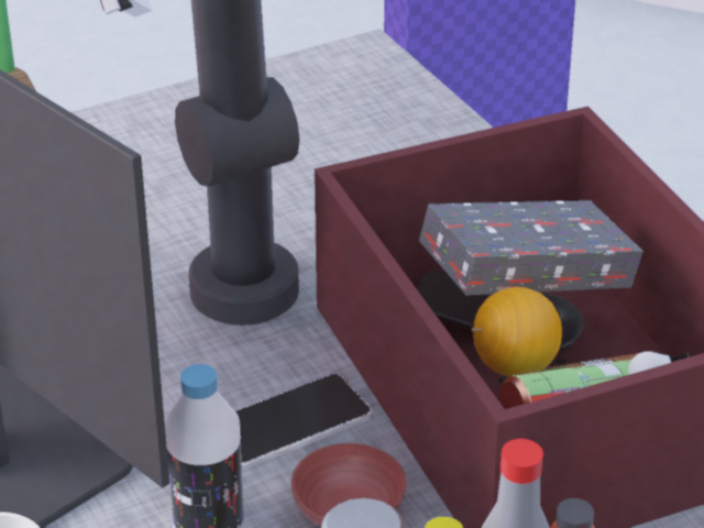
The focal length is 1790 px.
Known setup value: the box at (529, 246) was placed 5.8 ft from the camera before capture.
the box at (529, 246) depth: 5.8 ft
